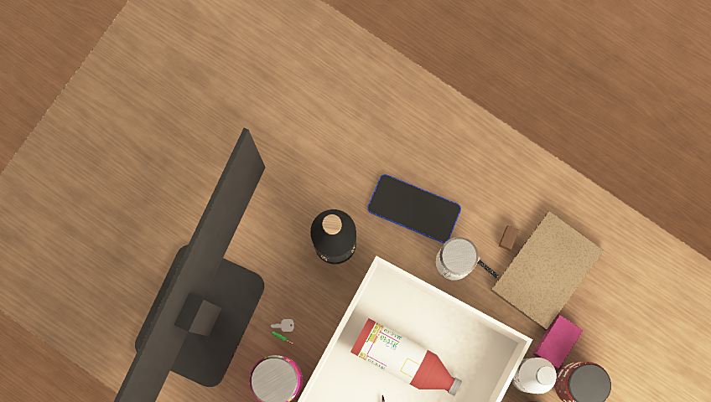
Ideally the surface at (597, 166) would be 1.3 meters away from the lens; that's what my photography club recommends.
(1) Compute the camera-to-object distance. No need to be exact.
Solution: About 2.9 meters
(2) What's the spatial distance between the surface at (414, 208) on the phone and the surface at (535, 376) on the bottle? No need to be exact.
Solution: About 0.4 meters
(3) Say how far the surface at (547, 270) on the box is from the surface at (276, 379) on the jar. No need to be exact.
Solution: About 0.5 meters
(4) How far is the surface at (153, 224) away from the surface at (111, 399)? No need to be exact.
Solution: About 0.7 meters
